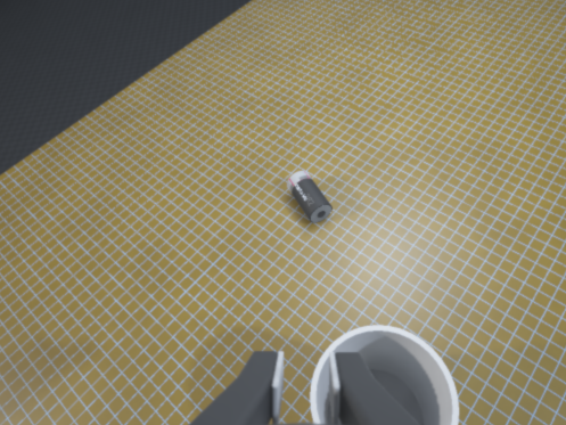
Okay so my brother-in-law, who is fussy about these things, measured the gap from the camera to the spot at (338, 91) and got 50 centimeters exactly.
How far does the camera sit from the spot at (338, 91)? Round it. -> 50 centimeters
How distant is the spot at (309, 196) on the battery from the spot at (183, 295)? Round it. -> 15 centimeters
